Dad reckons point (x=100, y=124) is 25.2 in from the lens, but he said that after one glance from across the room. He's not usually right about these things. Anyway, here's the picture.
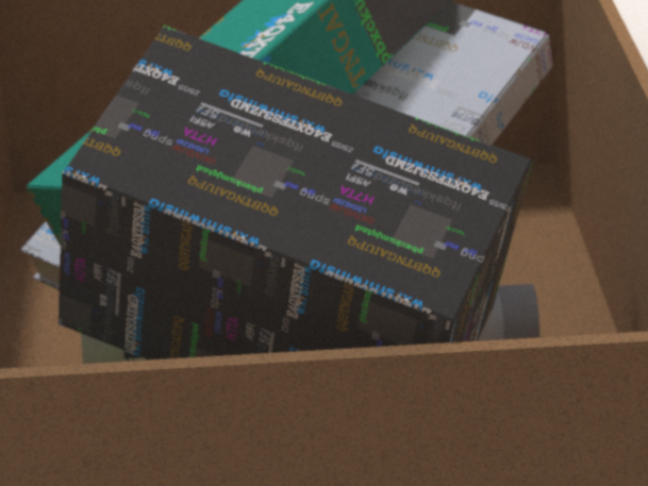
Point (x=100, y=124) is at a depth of 25.1 in.
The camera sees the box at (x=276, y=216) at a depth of 24.4 in.
